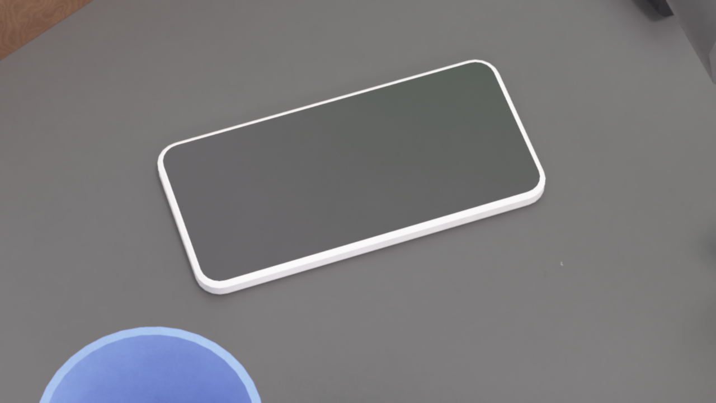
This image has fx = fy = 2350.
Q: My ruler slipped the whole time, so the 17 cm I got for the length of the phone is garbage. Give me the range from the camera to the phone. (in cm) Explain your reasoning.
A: Physical span ≈ 14.7 cm
Endpoints: (177, 225), (521, 124)
Span in pixels = √((521 - 177)² + (225 - 124)²) = 359 px
Distance from the camera = focal length · physical span / span in pixels = 2350 · 14.7 / 359 = 96.2 cm
